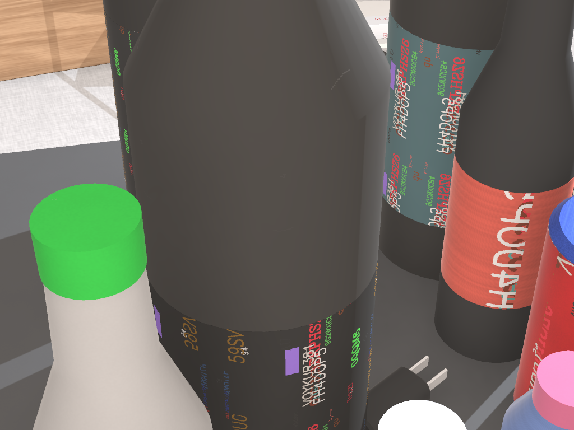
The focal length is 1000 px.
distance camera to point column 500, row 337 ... 531 mm
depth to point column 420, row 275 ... 598 mm
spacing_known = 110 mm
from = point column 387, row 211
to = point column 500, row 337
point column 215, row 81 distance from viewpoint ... 303 mm
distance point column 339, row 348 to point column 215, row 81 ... 123 mm
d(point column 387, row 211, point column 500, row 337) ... 110 mm
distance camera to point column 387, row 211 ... 613 mm
